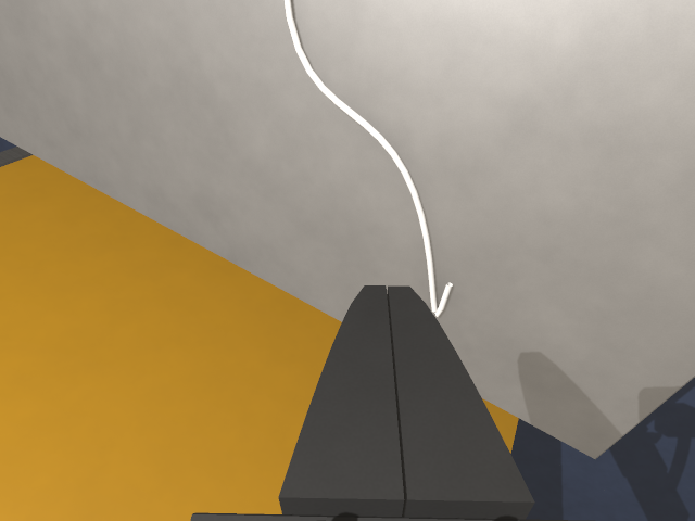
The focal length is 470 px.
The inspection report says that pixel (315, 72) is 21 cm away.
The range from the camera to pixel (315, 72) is 21 cm.
